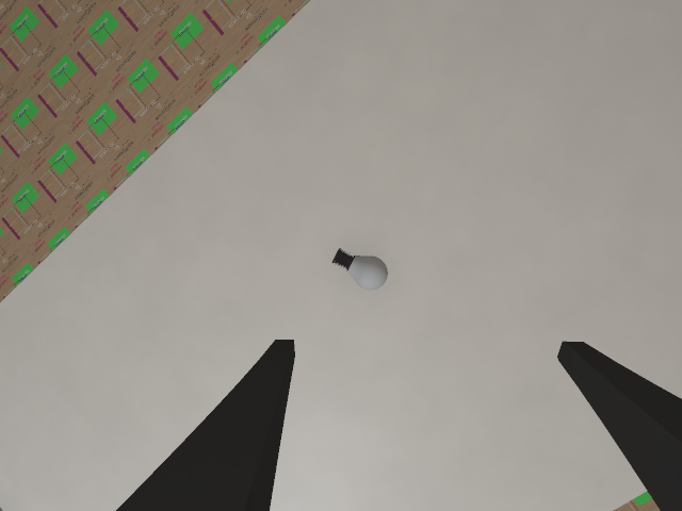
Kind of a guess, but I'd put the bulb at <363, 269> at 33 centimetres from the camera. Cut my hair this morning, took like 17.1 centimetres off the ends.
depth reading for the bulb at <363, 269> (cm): 30.4
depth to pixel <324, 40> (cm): 31.8
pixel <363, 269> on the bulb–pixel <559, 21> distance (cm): 27.7
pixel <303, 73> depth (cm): 32.3
